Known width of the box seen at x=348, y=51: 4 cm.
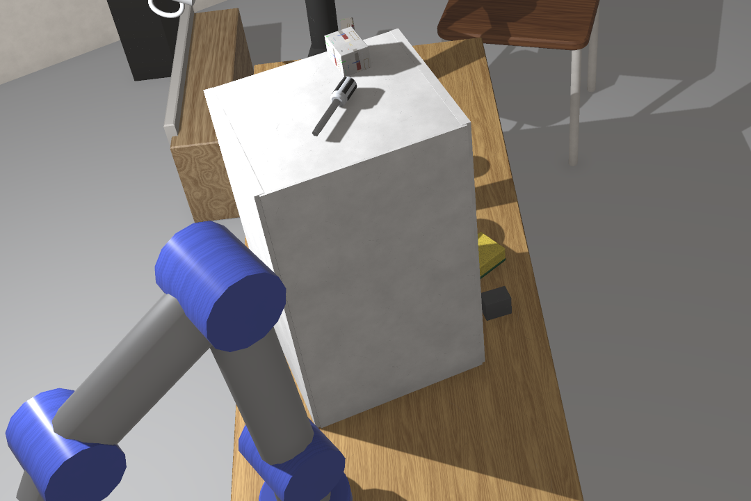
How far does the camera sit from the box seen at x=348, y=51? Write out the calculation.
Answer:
True size = 4.0 cm (as stated)
Endpoints: (329, 58), (365, 45)
Size in the image = √((365 − 329)² + (58 − 45)²) = 38 px
Focal length ≈ 1020 px
Distance from the camera = focal length × true size ÷ size in the image = 1020 × 4.0 ÷ 38 = 107.4 cm
